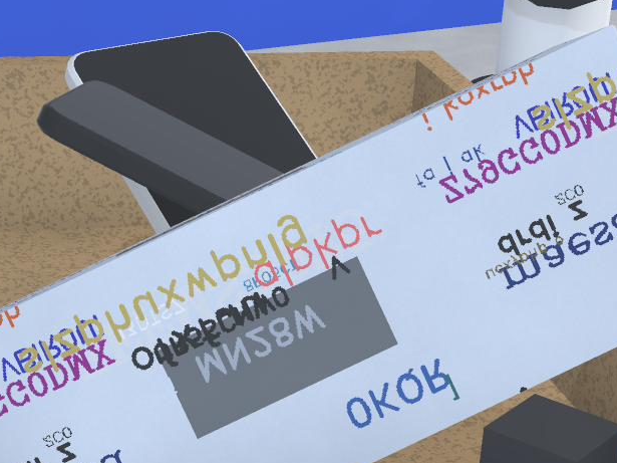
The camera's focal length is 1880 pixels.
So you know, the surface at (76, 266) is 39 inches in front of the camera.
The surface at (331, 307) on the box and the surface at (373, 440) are 1.8 inches apart.
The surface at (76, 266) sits 39 inches from the camera.
